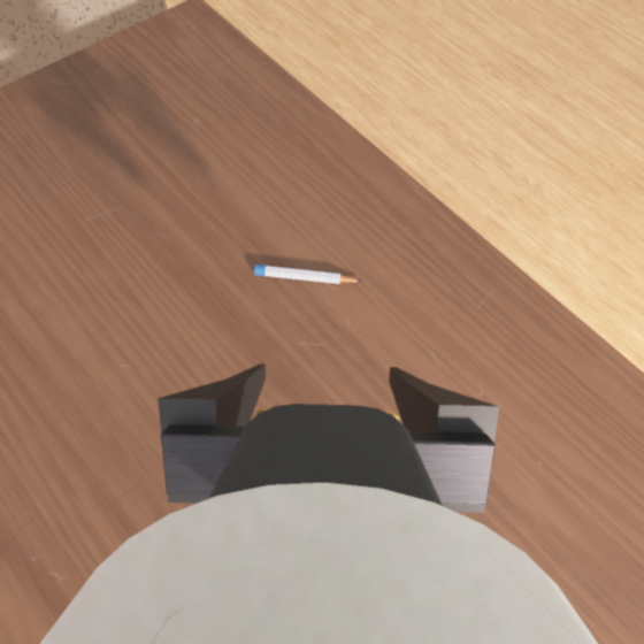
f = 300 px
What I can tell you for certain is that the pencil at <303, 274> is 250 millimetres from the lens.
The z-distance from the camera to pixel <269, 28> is 1375 millimetres.
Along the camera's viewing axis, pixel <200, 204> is 272 millimetres out.
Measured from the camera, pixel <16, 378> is 219 millimetres away.
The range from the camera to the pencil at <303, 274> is 250 millimetres.
